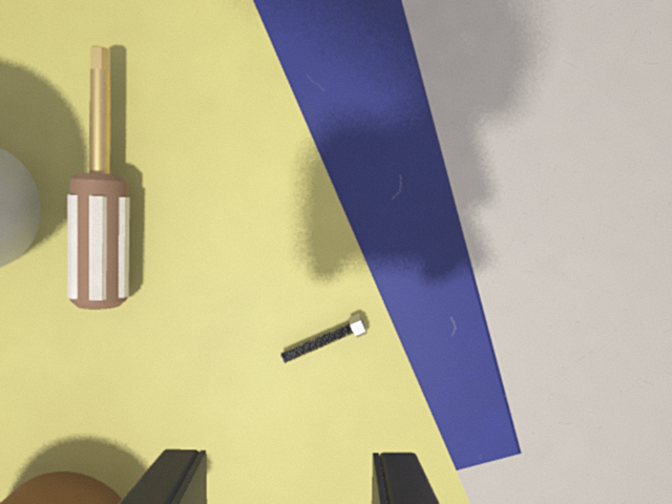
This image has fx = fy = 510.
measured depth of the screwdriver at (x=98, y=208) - 0.218 m
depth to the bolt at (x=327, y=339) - 0.24 m
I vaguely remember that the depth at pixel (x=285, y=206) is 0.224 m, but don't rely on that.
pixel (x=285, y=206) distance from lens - 0.241 m
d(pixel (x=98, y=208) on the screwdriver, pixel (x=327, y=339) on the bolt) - 0.117 m
